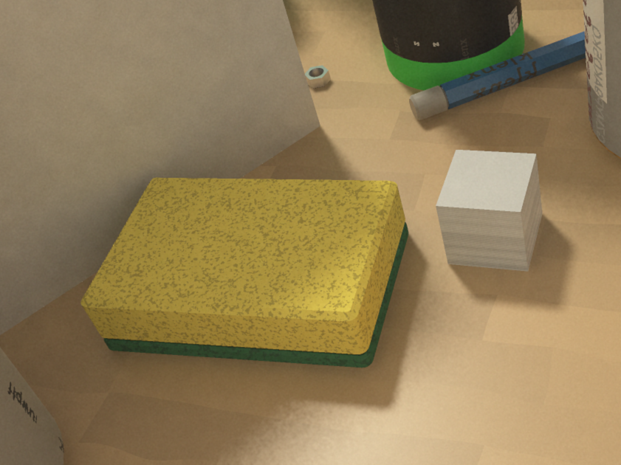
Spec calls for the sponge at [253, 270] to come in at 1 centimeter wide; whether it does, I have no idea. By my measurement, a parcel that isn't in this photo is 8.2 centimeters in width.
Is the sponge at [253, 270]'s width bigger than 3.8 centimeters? yes
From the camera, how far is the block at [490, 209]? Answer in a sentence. Along the camera's viewing axis, the block at [490, 209] is 30 centimeters out.
